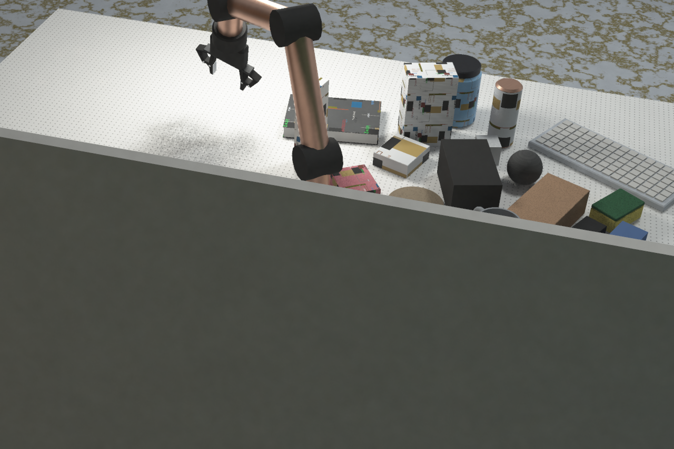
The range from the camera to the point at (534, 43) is 399 centimeters.
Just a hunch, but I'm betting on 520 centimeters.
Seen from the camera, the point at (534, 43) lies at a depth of 399 centimeters.
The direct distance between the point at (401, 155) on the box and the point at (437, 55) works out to 202 centimeters.
